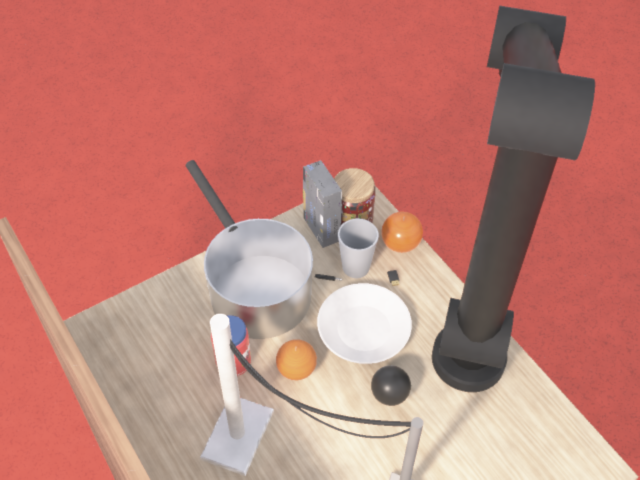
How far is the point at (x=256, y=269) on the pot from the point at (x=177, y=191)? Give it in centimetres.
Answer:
Approx. 137 cm.
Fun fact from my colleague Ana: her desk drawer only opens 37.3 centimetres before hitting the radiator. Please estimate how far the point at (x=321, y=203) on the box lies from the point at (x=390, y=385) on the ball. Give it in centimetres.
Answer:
Approx. 38 cm.
